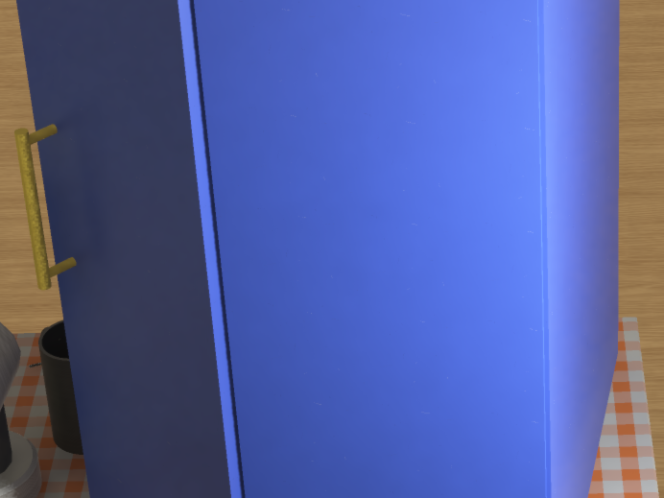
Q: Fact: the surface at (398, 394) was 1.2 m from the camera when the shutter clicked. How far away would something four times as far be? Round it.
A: 4.8 m.
